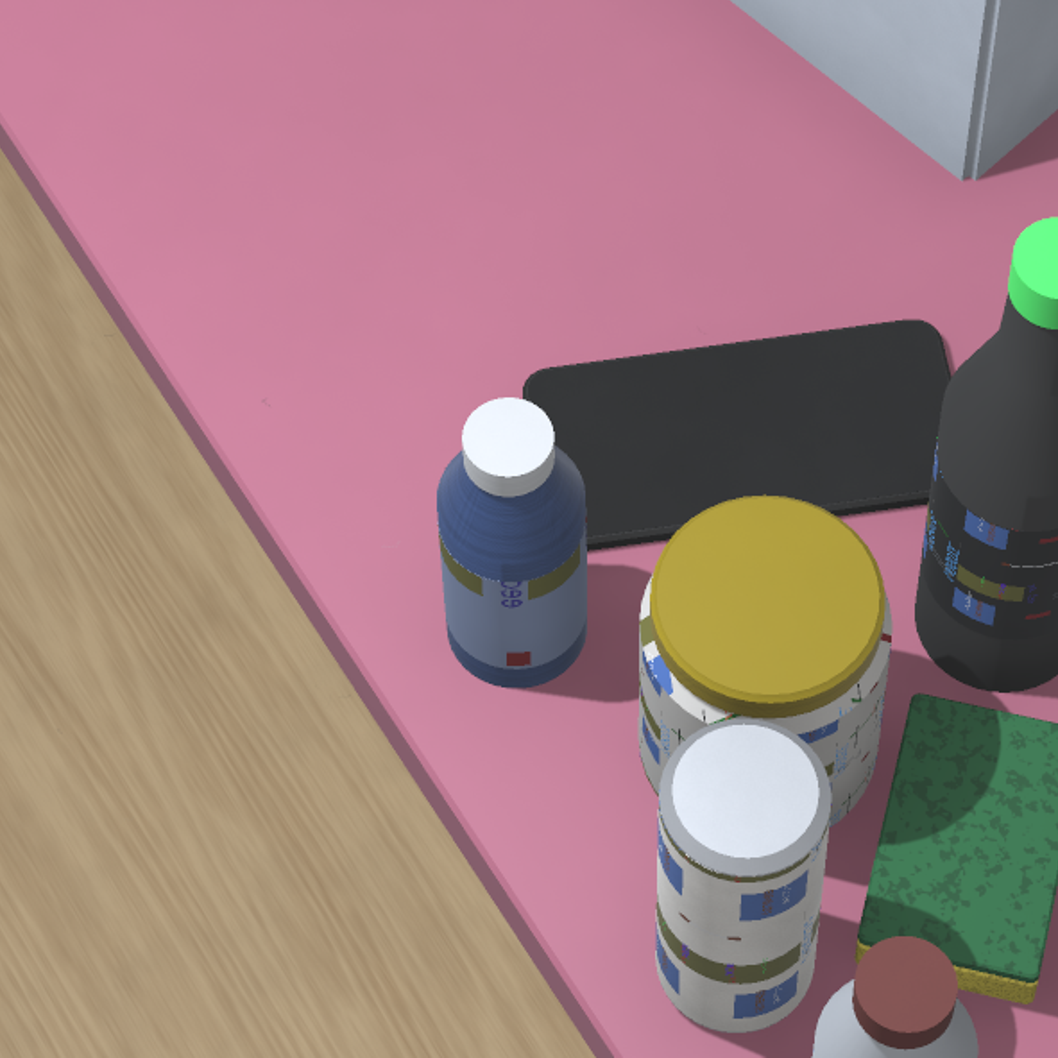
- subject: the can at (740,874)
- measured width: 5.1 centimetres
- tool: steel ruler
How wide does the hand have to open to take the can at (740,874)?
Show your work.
Physical size = 5.1 cm (as stated)
There's nothing to calculate: the width is 5.1 cm.
